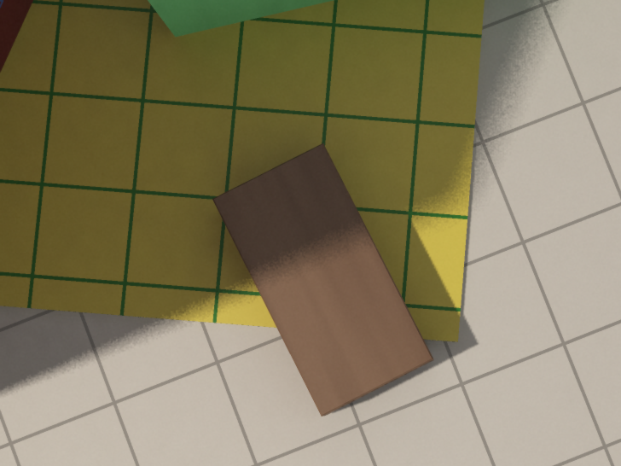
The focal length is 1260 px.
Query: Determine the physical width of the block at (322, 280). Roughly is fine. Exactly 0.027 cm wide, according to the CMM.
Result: I think there's been a mix-up: it looks like 3 cm, not 0.027 cm.
